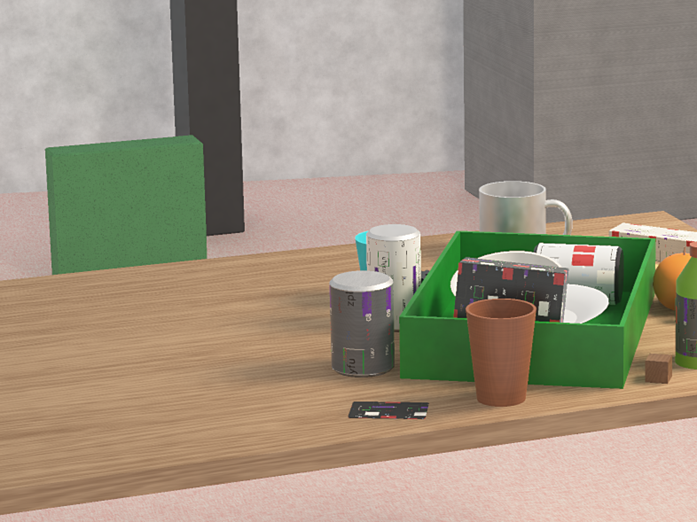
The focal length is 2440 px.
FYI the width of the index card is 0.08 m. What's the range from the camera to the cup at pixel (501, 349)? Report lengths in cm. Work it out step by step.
Real span ~ 6.6 cm
Endpoints: (471, 352), (530, 352)
Apparent span = 530 - 471 = 59 px
Distance from the camera = focal length * real span / apparent span = 2440 * 6.6 / 59 = 272.9 cm
